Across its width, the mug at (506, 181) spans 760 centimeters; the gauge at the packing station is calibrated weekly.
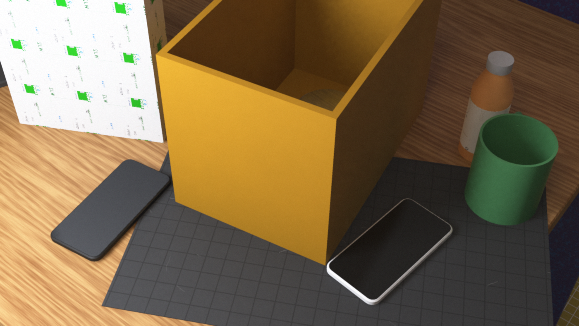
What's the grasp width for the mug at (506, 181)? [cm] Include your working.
760 centimeters can't be right, so I'll go by the picture.
Depth ~ 88.5 cm
Edges: (473, 155), (546, 181)
Size in the image = sqrt((546 - 473)**2 + (181 - 155)**2) = 77 px
Focal length ~ 780 px
Actual size = depth * size in the image / focal length = 88.5 * 77 / 780 = 8.7 cm
